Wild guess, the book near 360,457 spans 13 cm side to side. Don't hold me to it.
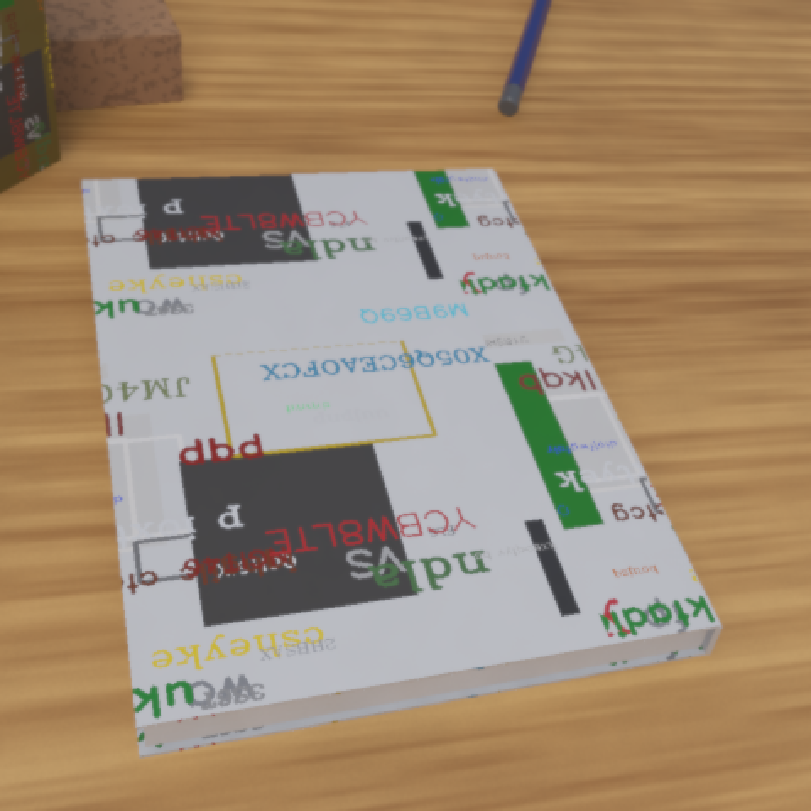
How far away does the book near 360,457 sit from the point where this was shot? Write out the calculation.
Actual span ≈ 14.3 cm
Opposite edges: (110, 469), (618, 418)
Apparent span = √((618 - 110)² + (469 - 418)²) = 511 px
Focal length ≈ 1220 px
Depth = focal length · actual span / apparent span = 1220 · 14.3 / 511 = 34.1 cm
